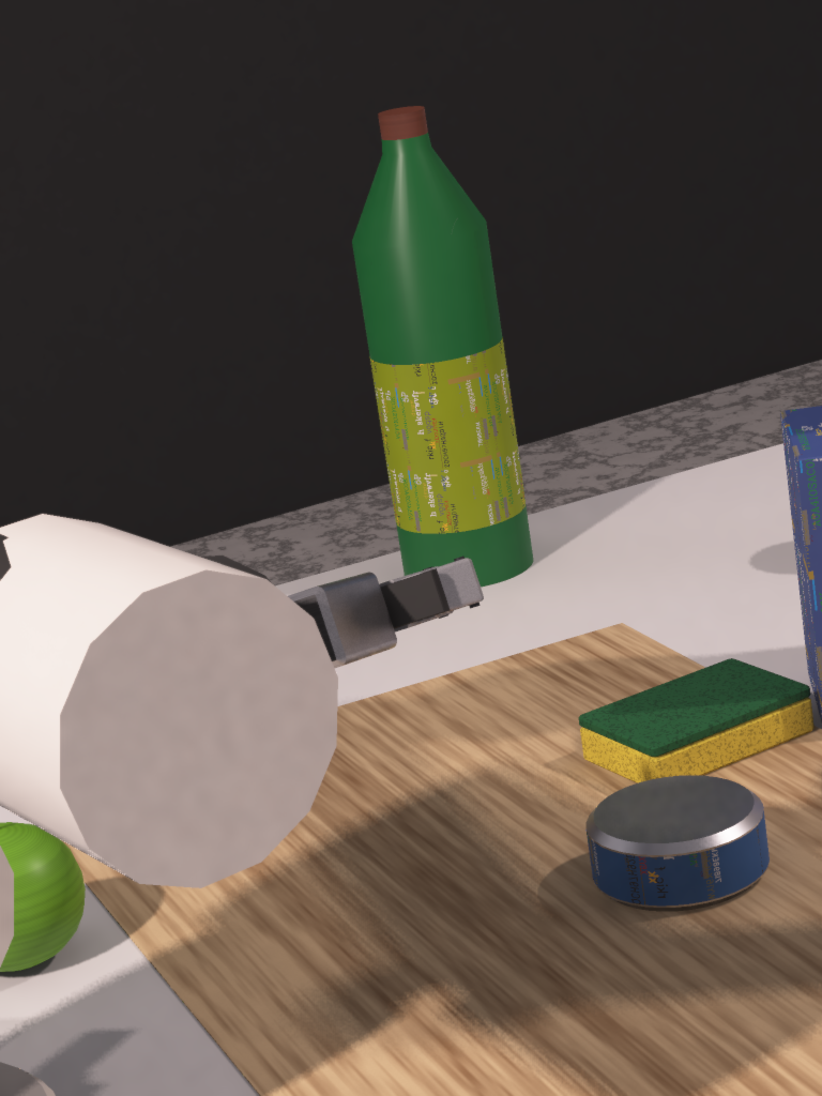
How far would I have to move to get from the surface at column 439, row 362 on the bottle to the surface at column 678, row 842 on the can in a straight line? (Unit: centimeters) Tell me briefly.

approx 53.3 centimetres

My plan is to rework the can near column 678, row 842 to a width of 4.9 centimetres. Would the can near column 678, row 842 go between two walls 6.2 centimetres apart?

Nope.

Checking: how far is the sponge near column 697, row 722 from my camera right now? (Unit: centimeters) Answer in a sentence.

It's about 133.7 centimetres away.

